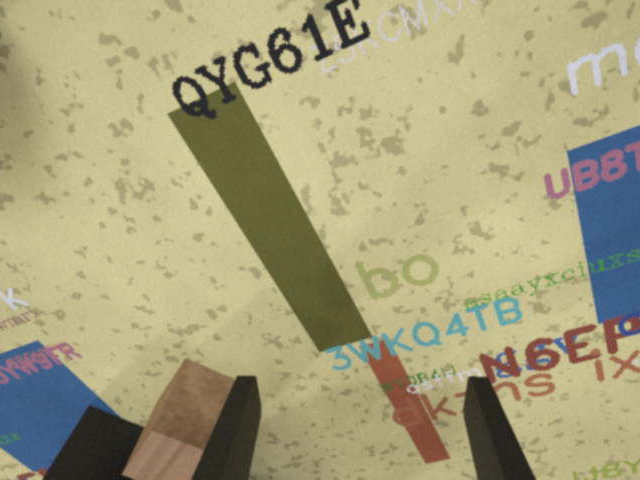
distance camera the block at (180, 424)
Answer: about 145 mm
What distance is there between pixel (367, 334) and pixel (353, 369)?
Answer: about 18 mm
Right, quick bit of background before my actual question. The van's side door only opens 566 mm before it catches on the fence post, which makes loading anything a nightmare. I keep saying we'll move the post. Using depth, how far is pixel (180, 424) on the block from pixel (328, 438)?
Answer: about 67 mm
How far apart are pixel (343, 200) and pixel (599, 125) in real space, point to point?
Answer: about 69 mm
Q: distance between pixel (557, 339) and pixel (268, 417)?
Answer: about 115 mm
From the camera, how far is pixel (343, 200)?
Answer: about 125 mm
